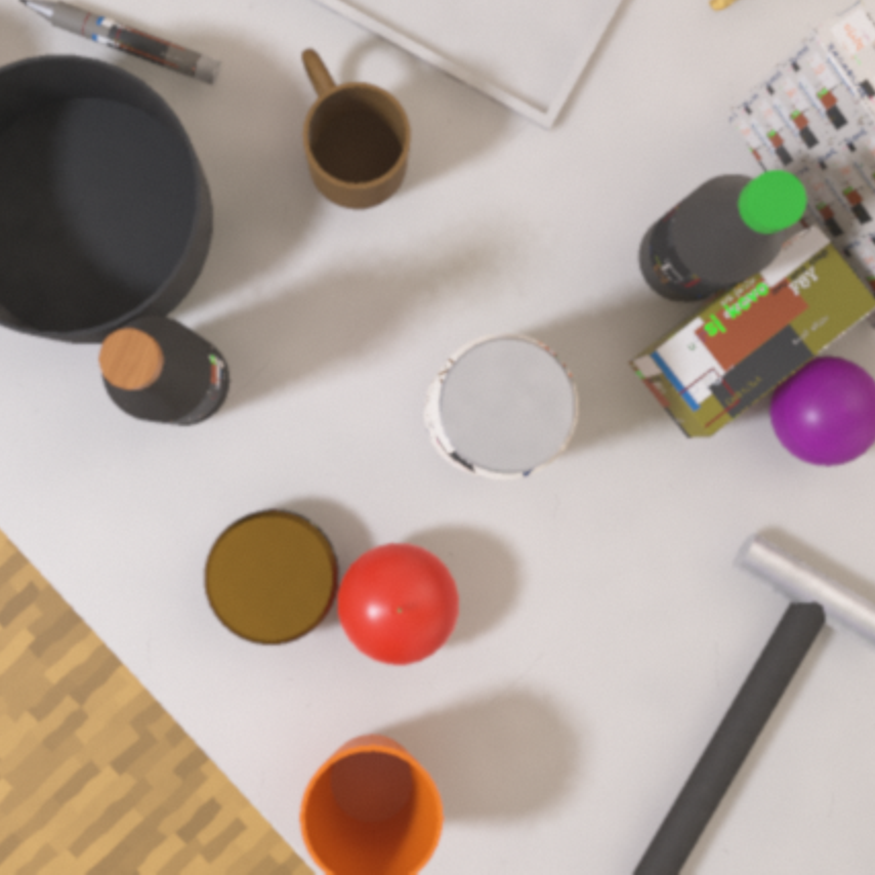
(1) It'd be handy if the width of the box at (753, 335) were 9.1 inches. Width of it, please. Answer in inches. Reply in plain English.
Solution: I'd estimate 2.5 inches.
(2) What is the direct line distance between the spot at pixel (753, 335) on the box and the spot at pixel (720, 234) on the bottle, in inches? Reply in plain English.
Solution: About 4.6 inches, straight-line.
